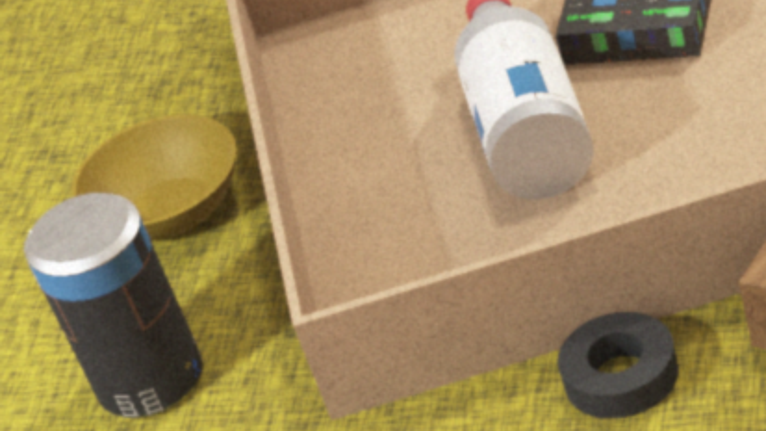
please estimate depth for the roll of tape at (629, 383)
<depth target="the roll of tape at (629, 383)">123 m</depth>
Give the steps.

123 m can't be right, so I'll go by the picture.
Real size: about 6.3 cm
Edge pixels: (563, 379), (674, 351)
Apparent size = sqrt((674 - 563)^2 + (379 - 351)^2) = 114 px
Focal length: about 2250 px
Distance from the camera = focal length * real size / apparent size = 2250 * 6.3 / 114 = 124.3 cm
